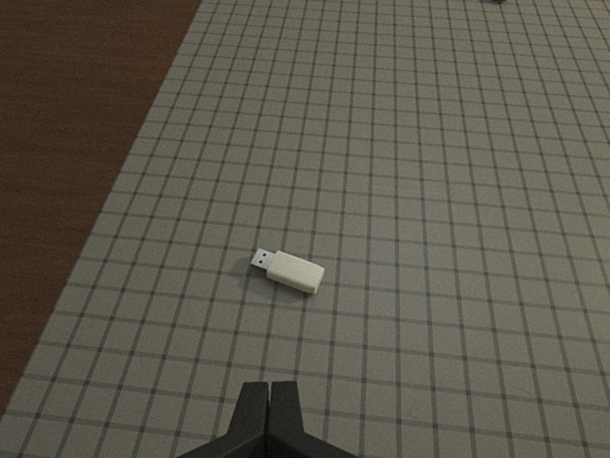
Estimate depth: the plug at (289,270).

approx. 25.1 cm

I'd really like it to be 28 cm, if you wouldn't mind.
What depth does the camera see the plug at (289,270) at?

approx. 25.1 cm

